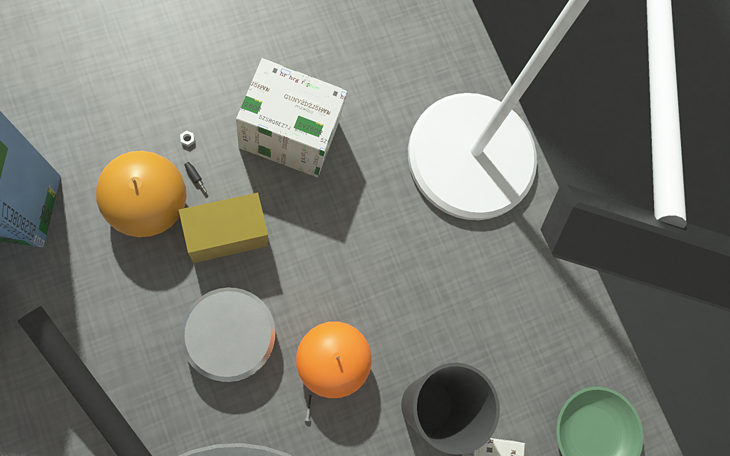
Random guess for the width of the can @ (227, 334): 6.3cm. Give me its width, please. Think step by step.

Distance: about 63.7 cm
Edge pixels: (181, 334), (275, 334)
Apparent size = 275 - 181 = 94 px
Focal length: about 700 px
Physical size = distance * apparent size / focal length = 63.7 * 94 / 700 = 8.6 cm
